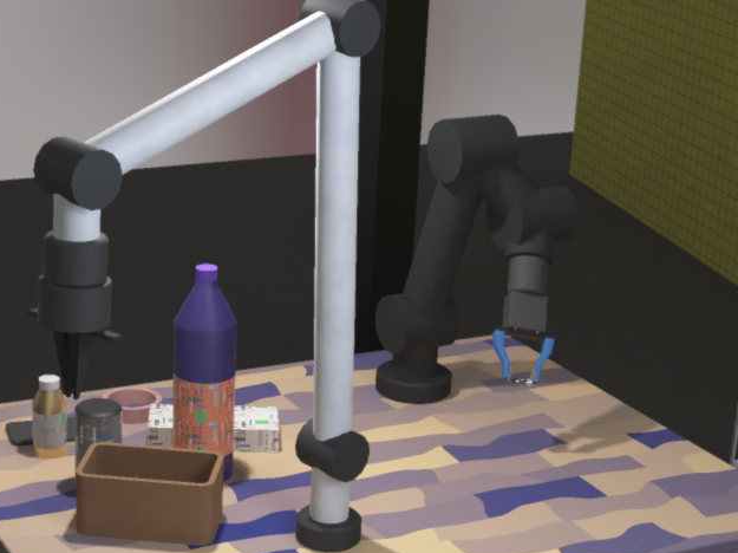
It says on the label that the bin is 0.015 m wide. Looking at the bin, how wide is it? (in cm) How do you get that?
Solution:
0.015 m can't be right, so I'll go by the picture.
Depth ~ 230.6 cm
Edge pixels: (75, 487), (222, 499)
Size in pixels = sqrt((222 - 75)**2 + (499 - 487)**2) = 147 px
Focal length ~ 1740 px
True size = depth * size in pixels / focal length = 230.6 * 147 / 1740 = 19.5 cm
